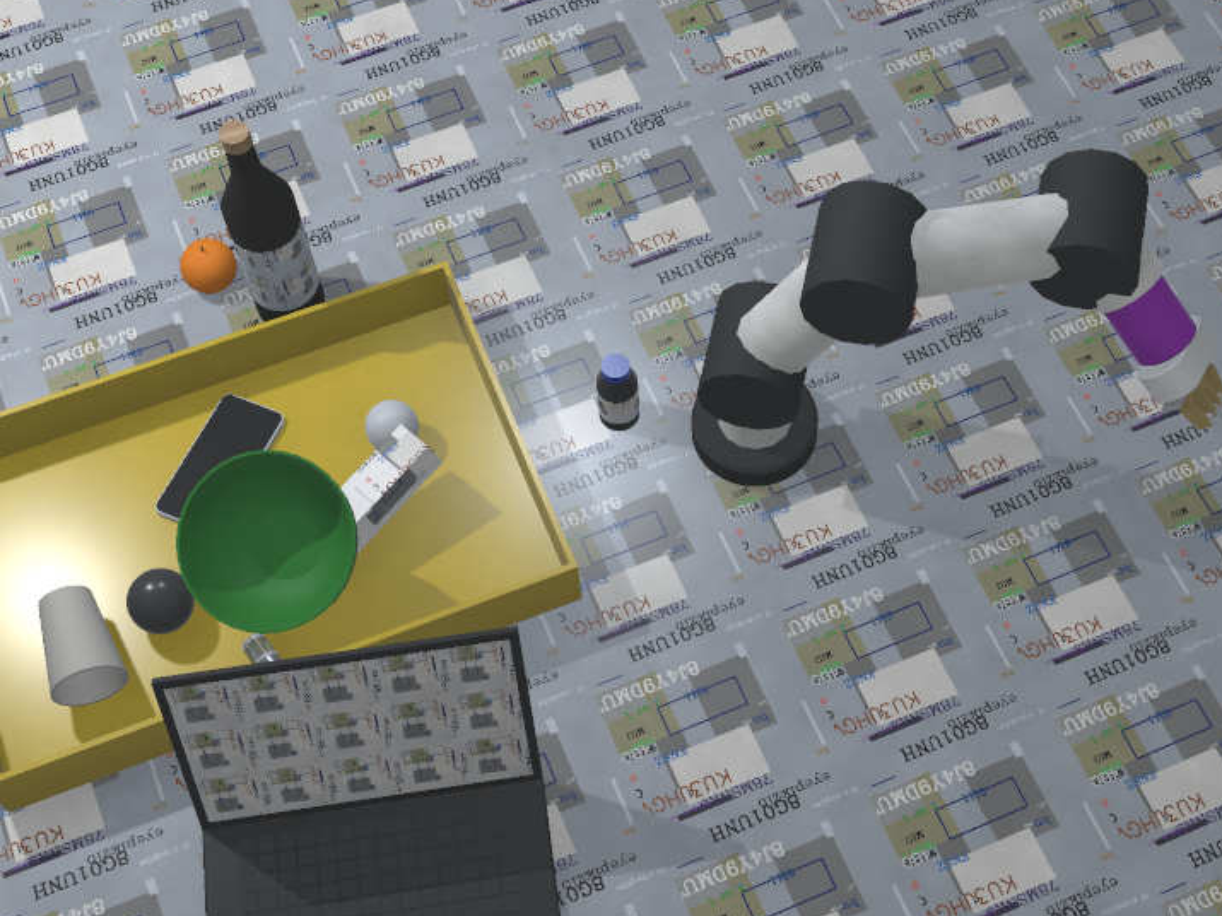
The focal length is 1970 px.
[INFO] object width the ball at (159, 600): 0.06m
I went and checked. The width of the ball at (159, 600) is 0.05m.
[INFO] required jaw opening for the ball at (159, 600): 0.05m
